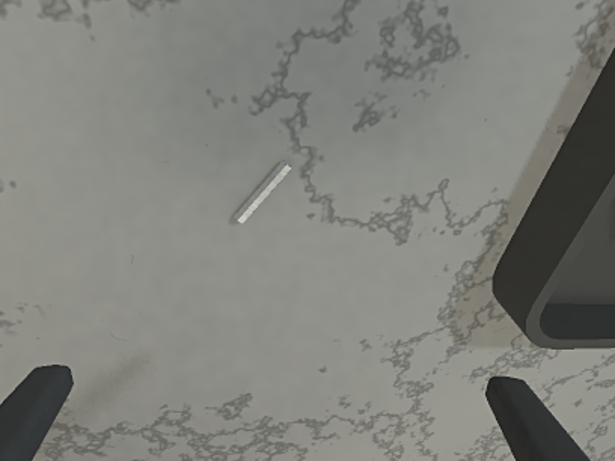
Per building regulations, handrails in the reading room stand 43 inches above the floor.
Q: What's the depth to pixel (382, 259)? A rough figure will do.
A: 9 inches.
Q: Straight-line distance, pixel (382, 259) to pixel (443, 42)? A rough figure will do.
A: 4 inches.
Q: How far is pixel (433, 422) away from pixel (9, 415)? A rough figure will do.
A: 12 inches.
